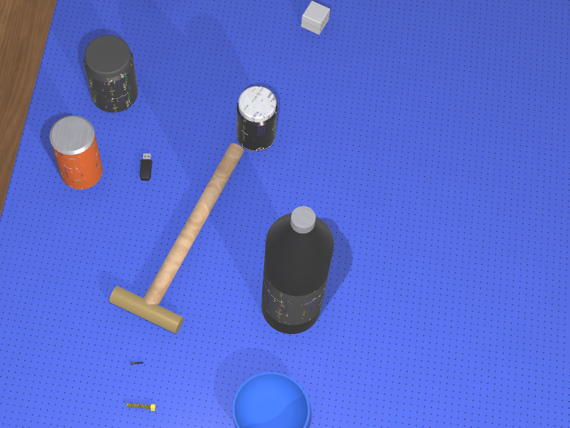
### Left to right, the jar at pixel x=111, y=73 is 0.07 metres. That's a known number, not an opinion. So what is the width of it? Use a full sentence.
In reality, the jar at pixel x=111, y=73 is 0.07 metres wide.

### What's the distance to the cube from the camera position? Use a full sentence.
Measured from the camera, the cube is 1.71 metres away.

